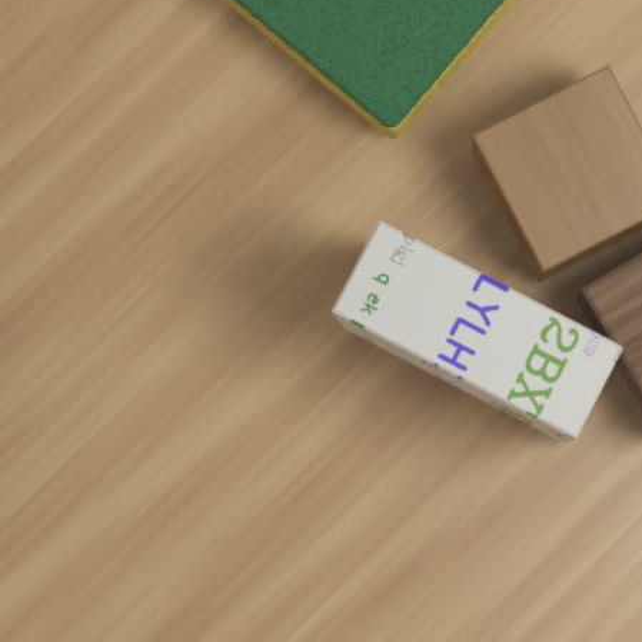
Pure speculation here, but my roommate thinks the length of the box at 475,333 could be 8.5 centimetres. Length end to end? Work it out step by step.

Depth ~ 72.2 cm
Endpoints: (354, 270), (596, 396)
Size in pixels = sqrt((596 - 354)**2 + (396 - 270)**2) = 273 px
Focal length ~ 2670 px
Actual size = depth * size in pixels / focal length = 72.2 * 273 / 2670 = 7.4 cm
